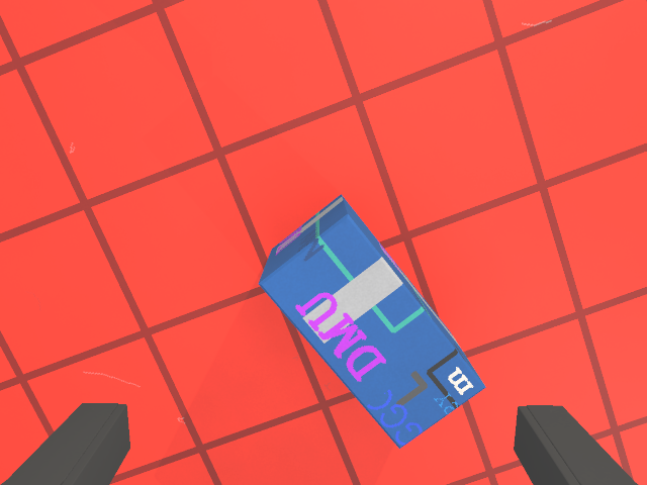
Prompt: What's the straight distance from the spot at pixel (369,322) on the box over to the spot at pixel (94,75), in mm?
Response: about 135 millimetres

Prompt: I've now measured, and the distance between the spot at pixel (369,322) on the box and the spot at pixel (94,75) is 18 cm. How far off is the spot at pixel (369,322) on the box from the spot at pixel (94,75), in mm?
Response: 180 millimetres

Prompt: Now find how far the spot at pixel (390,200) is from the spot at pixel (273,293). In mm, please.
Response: about 92 millimetres

